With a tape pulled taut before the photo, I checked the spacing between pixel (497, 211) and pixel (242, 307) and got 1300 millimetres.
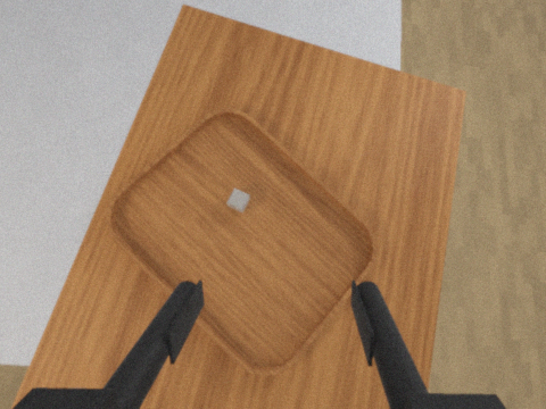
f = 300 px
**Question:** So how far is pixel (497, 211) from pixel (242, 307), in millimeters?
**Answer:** 1300

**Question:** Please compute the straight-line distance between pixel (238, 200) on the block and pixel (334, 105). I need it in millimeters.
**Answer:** 189

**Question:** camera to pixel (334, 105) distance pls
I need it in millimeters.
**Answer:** 407

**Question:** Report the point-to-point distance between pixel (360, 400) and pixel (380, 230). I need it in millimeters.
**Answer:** 193

